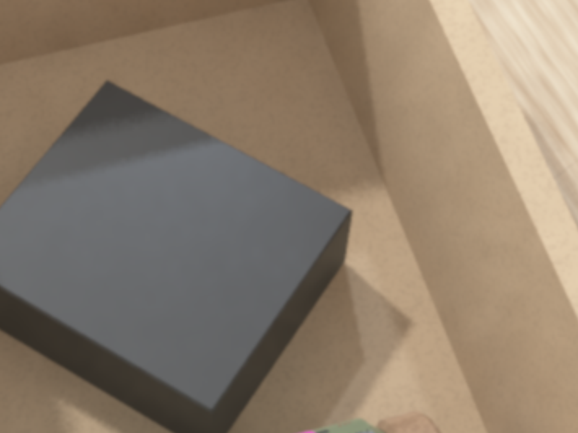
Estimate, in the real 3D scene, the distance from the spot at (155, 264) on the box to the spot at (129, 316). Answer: 21 millimeters
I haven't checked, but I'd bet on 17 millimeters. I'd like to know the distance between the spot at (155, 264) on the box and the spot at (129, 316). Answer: 21 millimeters
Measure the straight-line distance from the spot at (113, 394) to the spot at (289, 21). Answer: 176 millimeters
